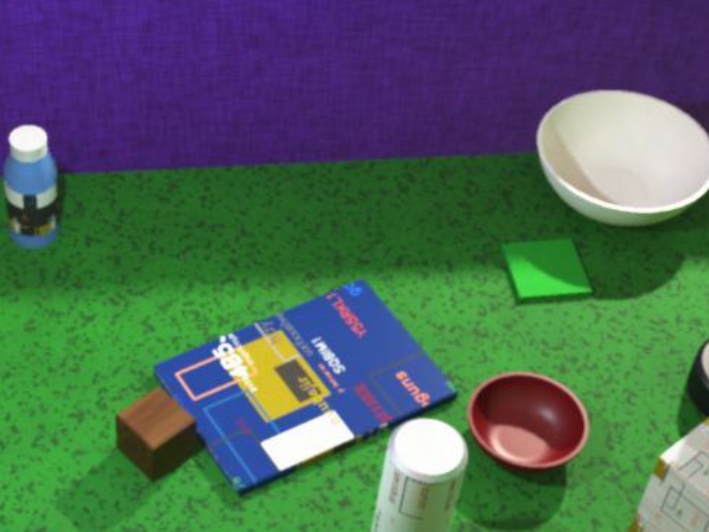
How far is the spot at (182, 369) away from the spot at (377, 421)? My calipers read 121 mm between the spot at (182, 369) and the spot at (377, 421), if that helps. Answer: Based on your figure, 121 mm.
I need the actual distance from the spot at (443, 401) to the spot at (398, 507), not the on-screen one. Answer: 146 mm
